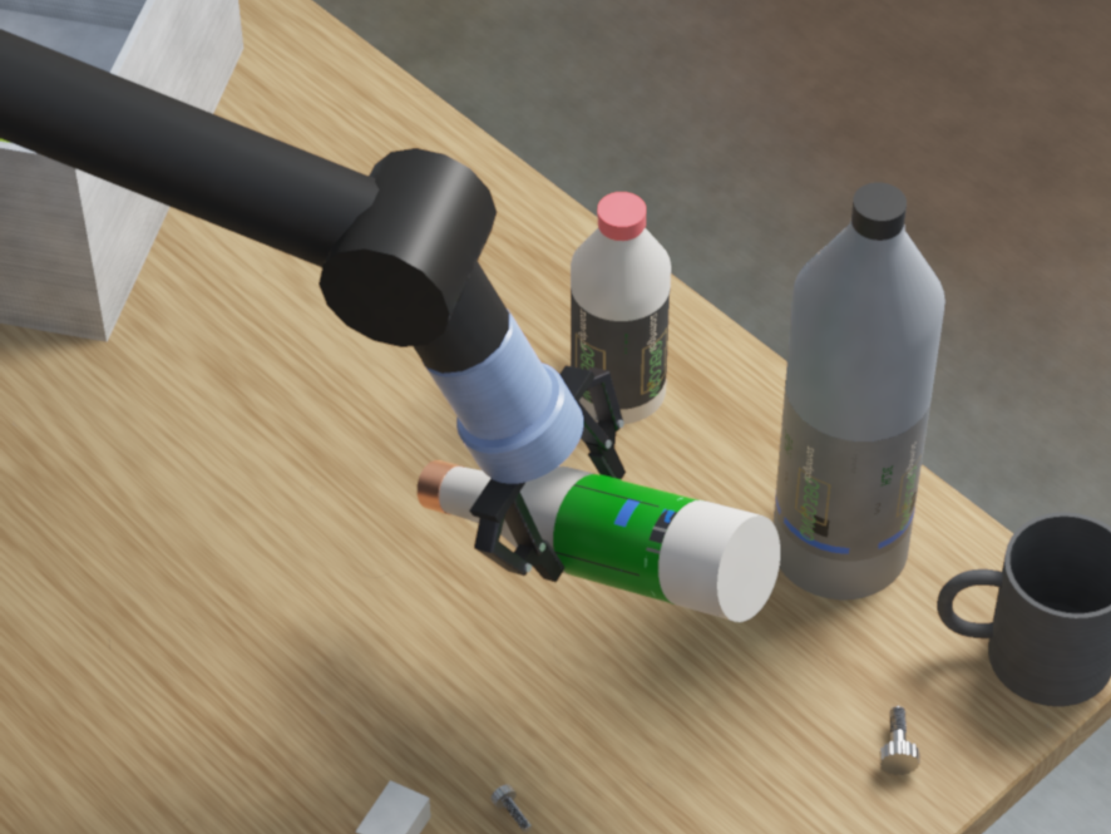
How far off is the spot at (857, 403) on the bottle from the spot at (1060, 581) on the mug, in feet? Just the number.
0.7

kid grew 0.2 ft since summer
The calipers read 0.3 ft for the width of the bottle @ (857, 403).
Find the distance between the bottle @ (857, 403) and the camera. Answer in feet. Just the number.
5.7

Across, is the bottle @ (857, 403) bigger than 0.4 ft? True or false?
False.

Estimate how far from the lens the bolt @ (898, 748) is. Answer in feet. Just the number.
5.8

